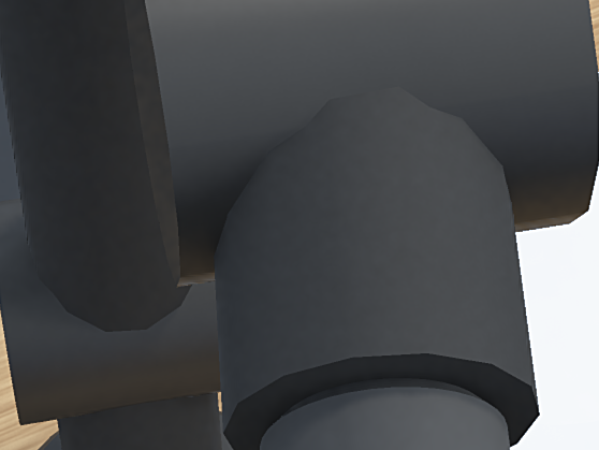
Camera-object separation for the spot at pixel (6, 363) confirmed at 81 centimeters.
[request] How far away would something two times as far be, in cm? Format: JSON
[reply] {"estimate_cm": 162}
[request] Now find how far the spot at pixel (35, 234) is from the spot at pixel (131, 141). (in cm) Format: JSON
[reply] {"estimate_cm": 6.6}
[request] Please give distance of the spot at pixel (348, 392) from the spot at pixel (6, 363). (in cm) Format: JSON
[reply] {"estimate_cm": 48.9}
